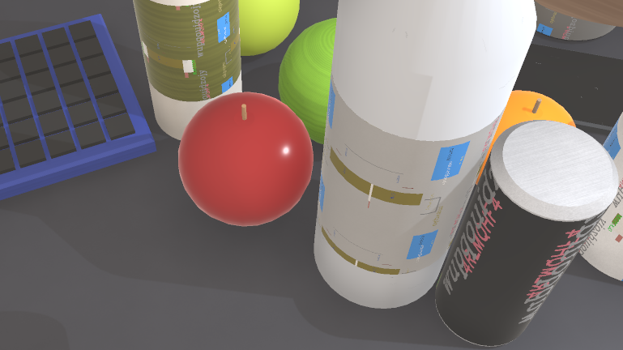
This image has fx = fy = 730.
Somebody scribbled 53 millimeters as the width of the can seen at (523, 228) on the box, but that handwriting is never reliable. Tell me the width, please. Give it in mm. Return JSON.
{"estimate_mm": 52}

